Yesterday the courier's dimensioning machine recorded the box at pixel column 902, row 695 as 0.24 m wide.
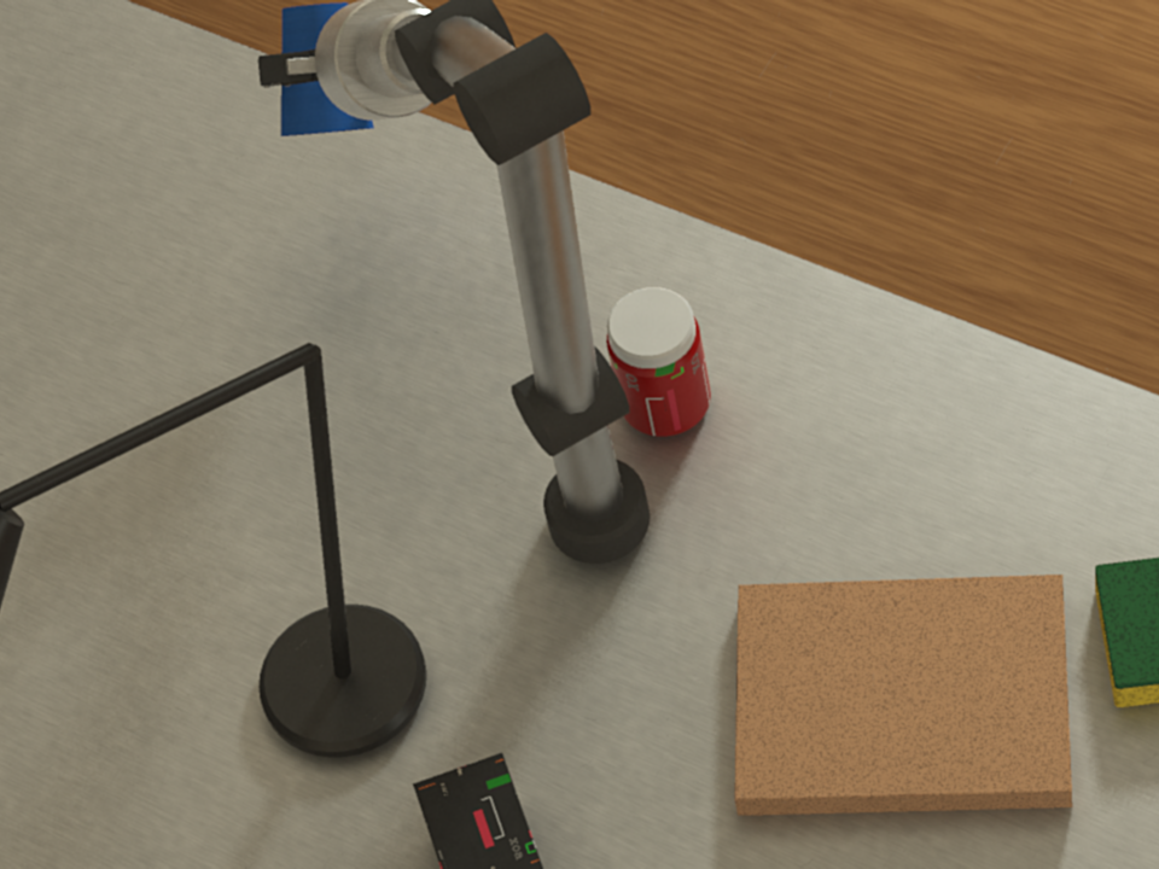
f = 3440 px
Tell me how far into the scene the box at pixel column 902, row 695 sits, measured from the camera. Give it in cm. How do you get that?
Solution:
Real size: about 24.0 cm, as given
Edges: (736, 699), (1066, 690)
Apparent size = sqrt((1066 - 736)^2 + (699 - 690)^2) = 330 px
Distance = focal length * real size / apparent size = 3440 * 24.0 / 330 = 250.2 cm
